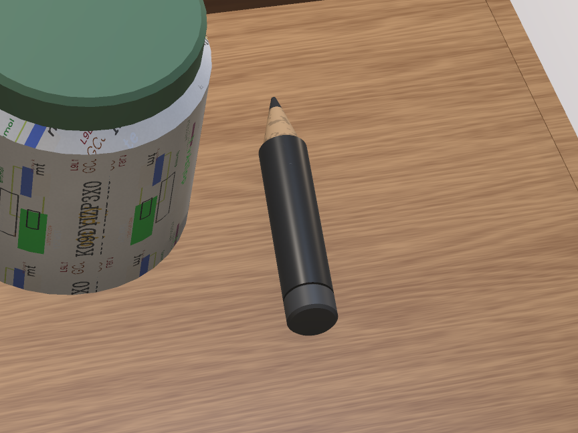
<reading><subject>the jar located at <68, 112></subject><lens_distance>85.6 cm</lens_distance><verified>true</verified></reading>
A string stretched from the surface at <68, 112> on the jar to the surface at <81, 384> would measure 11.7 cm.
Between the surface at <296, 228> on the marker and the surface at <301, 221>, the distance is 0.4 cm.
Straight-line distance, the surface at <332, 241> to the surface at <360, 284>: 2.5 cm.
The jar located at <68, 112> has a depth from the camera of 85.6 cm.
